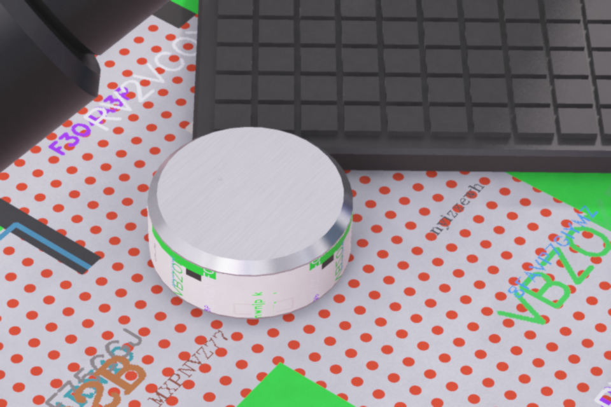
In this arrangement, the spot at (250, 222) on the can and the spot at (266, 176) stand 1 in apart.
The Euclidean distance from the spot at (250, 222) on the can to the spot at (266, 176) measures 1 in.
